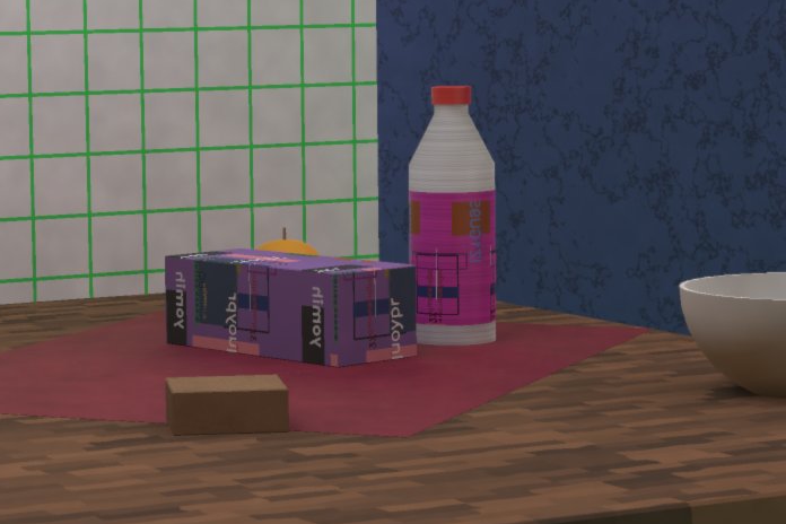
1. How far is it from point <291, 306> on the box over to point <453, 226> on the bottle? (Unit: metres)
0.15
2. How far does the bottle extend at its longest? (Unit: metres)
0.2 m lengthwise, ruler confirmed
0.2
